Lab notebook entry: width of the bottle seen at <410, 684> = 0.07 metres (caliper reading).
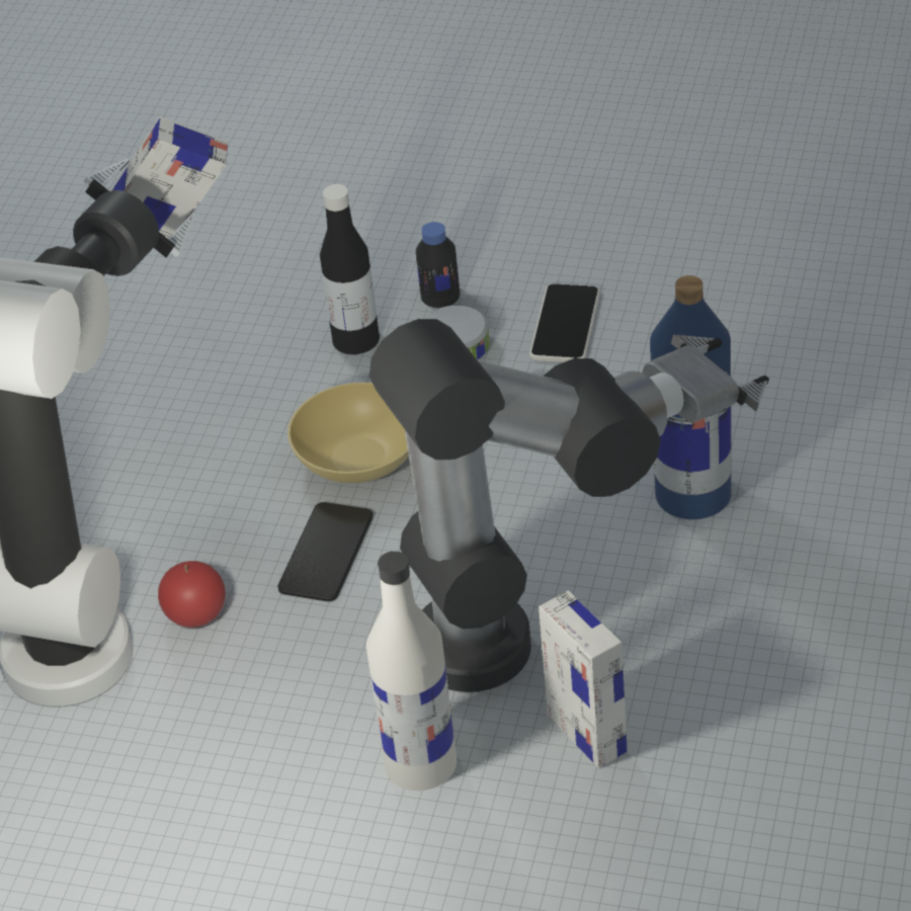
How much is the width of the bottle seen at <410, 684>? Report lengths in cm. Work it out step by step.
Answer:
Physical span = 7.0 cm (as stated)
There's nothing to calculate: the width is 7.0 cm.
